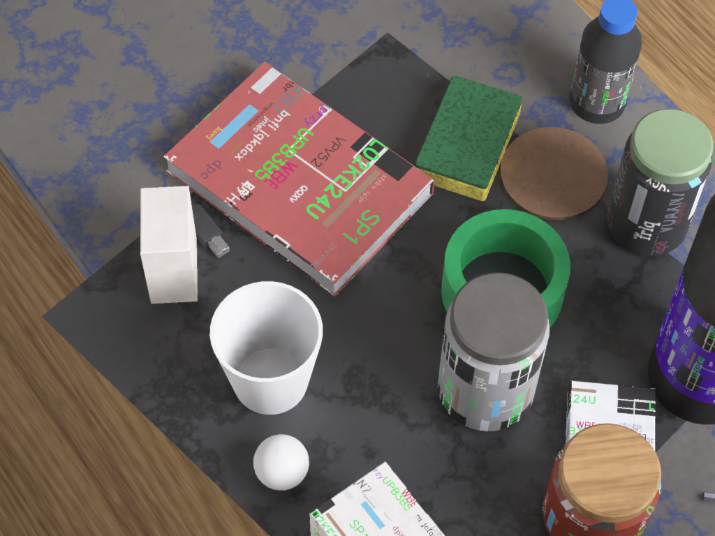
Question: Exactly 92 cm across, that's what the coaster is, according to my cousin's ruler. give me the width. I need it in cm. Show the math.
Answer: 92 cm can't be right, so I'll go by the picture.
Distance ≈ 141.5 cm
Endpoints: (500, 173), (607, 173)
Size in the image = 607 - 500 = 107 px
Focal length ≈ 1640 px
True size = distance · size in the image / focal length = 141.5 · 107 / 1640 = 9.2 cm
